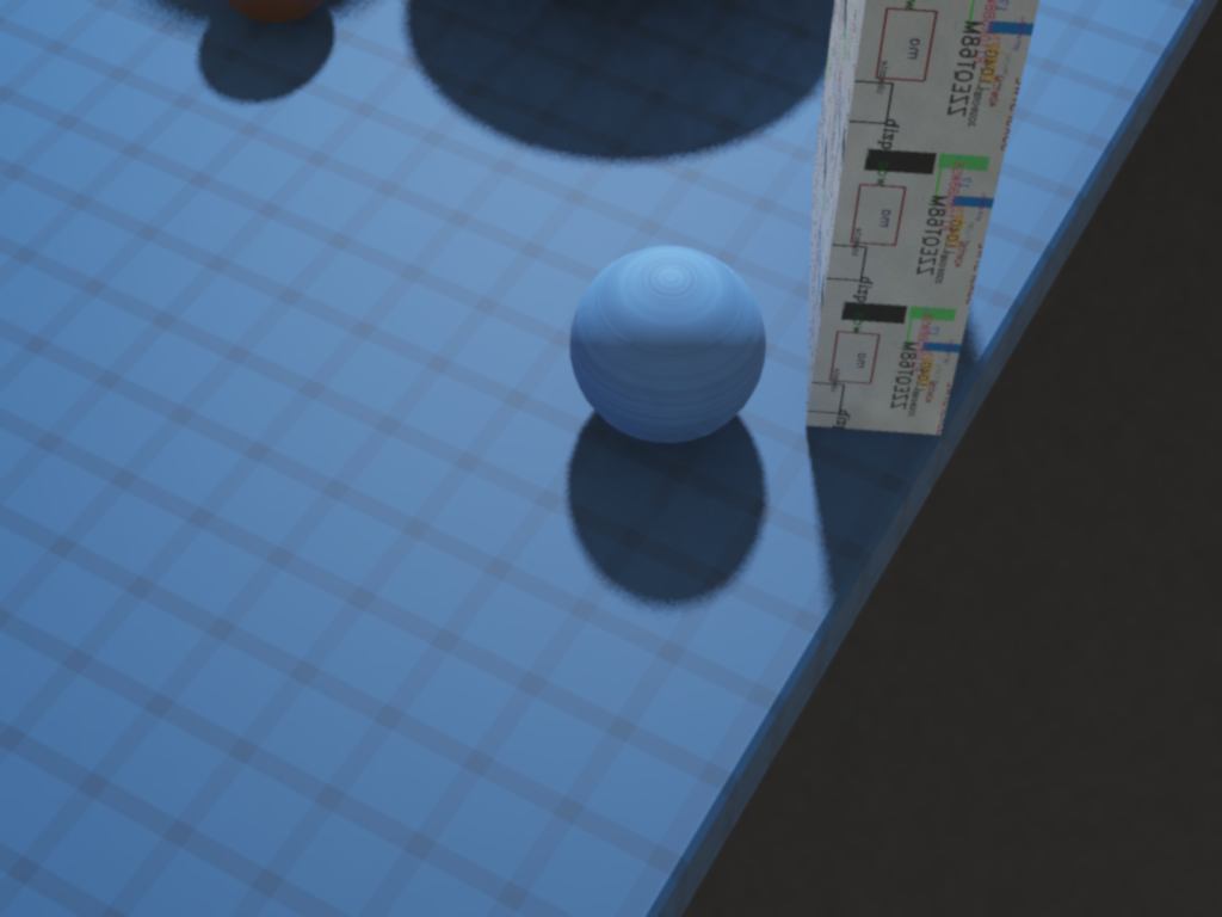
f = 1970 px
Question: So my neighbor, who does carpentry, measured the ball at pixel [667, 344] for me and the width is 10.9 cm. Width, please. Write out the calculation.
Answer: True size: about 10.9 cm (as stated)
There's nothing to calculate: the width is 10.9 cm.
